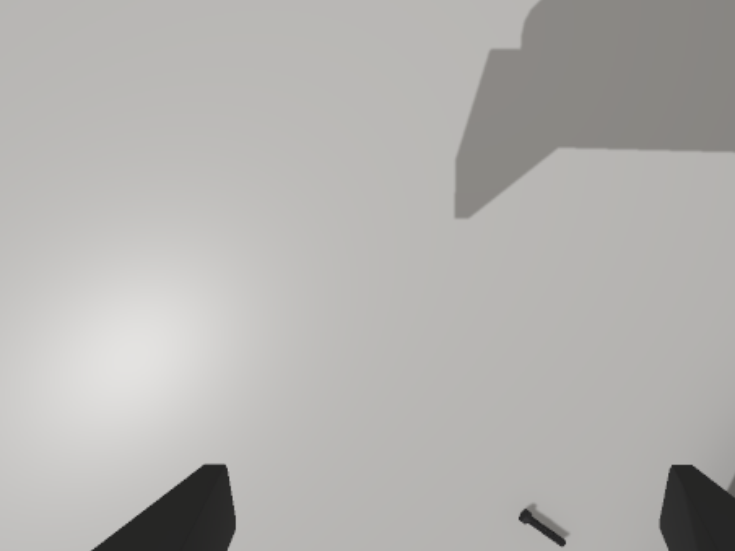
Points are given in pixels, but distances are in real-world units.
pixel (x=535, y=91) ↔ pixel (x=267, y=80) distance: 2.8 inches
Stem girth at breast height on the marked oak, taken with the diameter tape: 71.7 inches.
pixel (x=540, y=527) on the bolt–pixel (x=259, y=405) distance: 4.3 inches
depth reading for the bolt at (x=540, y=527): 8.4 inches
